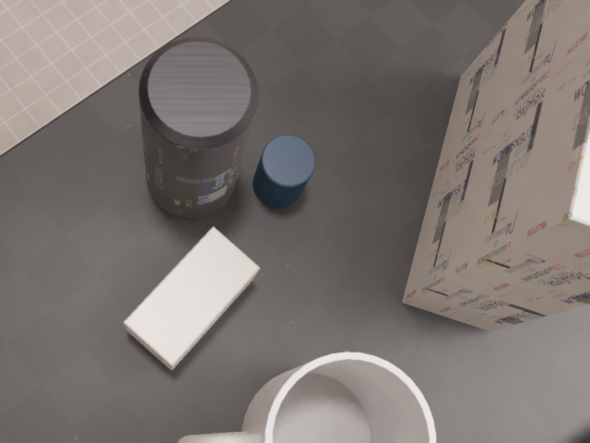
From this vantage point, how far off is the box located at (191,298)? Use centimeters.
42.4 centimeters
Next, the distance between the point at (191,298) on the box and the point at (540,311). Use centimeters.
18 centimeters
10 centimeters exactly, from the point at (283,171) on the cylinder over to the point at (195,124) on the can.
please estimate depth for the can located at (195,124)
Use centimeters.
35 centimeters
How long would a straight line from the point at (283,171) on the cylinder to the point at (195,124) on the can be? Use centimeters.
10 centimeters
